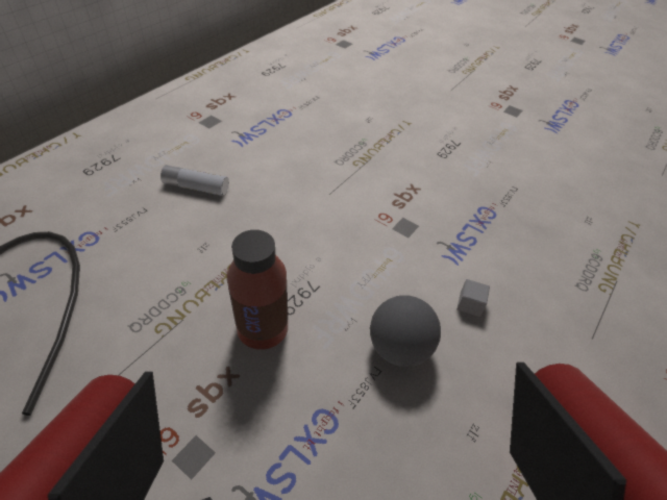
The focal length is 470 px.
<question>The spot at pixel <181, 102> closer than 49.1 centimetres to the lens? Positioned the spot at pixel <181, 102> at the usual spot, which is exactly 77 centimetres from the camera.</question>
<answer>Nope.</answer>
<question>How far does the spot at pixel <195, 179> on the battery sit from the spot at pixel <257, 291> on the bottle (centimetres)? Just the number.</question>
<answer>26.7</answer>
